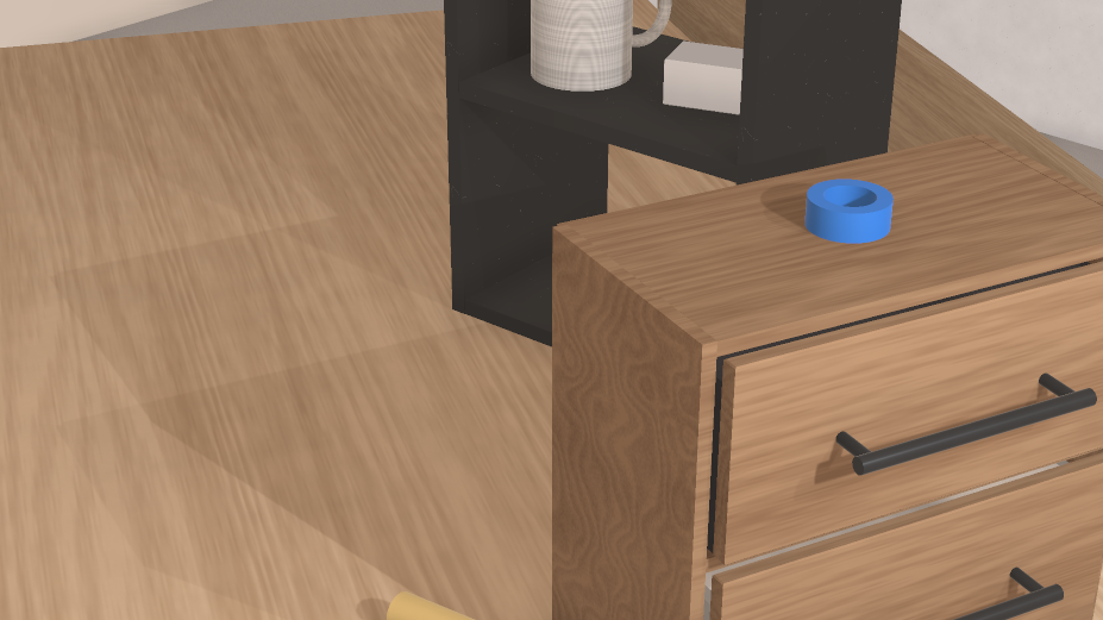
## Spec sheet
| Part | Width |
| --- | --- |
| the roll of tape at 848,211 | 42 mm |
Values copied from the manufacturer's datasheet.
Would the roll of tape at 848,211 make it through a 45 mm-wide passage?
Yes
